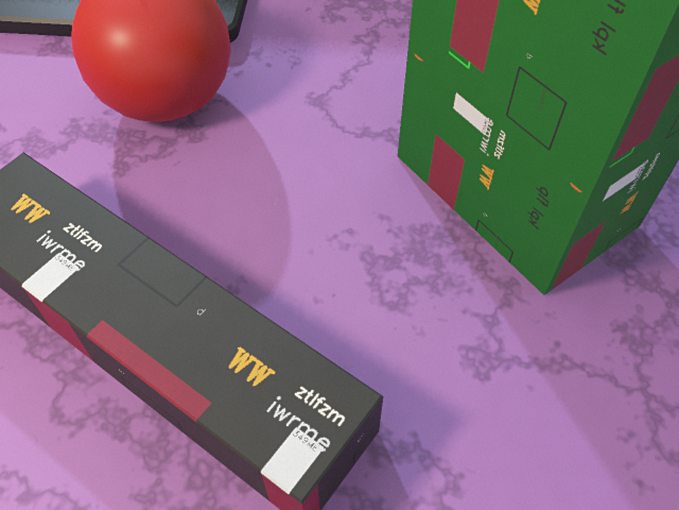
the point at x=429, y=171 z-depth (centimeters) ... 33.4
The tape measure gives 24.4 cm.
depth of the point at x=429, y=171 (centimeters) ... 24.4
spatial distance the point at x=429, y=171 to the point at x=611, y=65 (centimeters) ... 9.4
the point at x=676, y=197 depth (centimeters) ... 24.7
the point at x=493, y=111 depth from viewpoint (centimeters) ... 19.8
